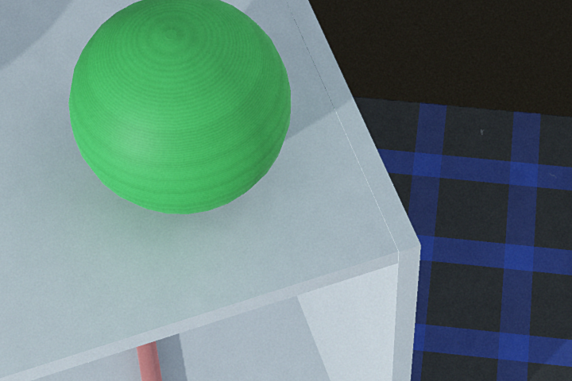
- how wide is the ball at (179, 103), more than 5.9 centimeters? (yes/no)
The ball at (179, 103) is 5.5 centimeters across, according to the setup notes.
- no
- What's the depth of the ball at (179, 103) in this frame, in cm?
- 37.5 centimeters
